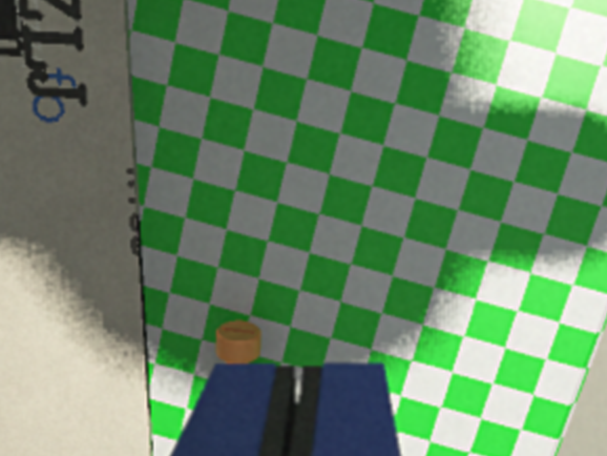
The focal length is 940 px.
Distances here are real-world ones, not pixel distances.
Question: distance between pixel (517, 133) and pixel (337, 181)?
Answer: 3.8 cm

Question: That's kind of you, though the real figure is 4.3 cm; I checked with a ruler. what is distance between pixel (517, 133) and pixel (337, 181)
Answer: 4.3 cm

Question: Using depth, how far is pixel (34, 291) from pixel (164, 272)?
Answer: 3.3 cm

